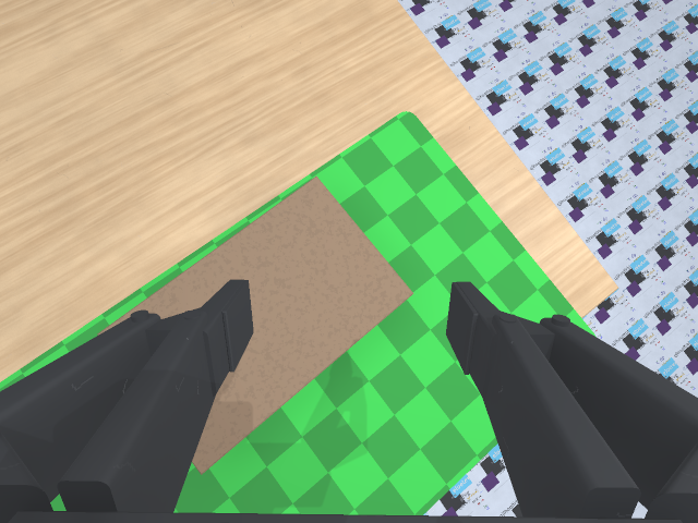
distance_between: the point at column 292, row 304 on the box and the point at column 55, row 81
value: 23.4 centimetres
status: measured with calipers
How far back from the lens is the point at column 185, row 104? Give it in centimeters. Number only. 25
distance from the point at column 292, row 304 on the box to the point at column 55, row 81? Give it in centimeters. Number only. 23.4
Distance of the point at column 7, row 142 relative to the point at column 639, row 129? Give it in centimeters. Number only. 152.1
